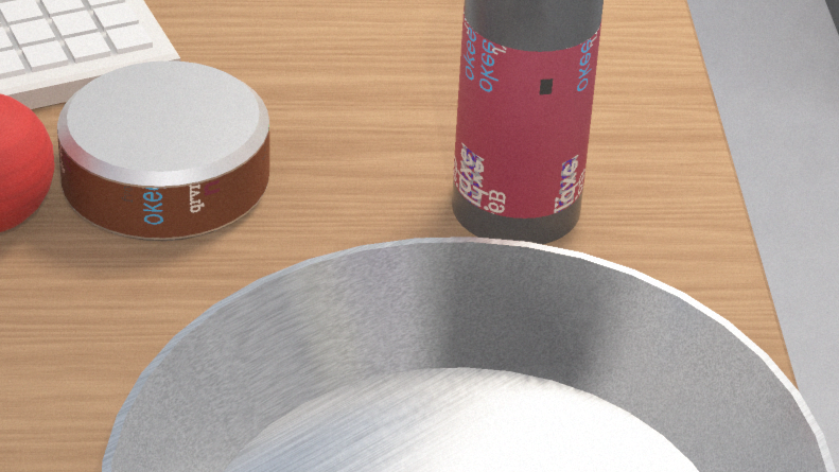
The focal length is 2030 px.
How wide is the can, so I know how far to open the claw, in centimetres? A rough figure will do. 8 cm.
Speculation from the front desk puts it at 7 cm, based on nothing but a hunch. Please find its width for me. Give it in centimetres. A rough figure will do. 8 cm.
